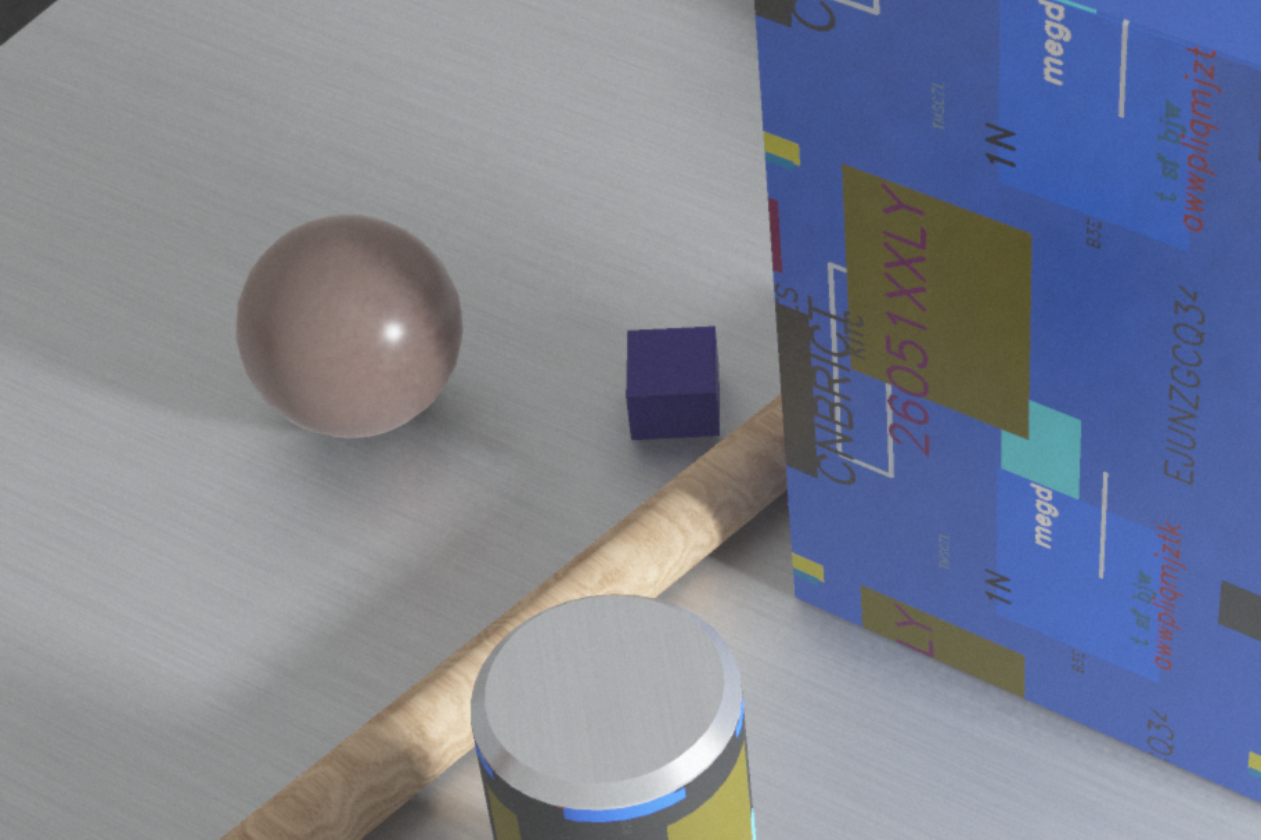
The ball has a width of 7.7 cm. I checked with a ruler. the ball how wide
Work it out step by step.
True size = 7.7 cm, as given
So the width is 7.7 cm.
